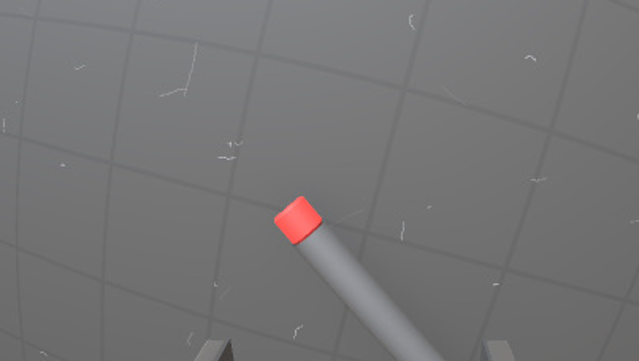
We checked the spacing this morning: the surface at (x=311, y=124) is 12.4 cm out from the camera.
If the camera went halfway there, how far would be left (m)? 0.062 meters
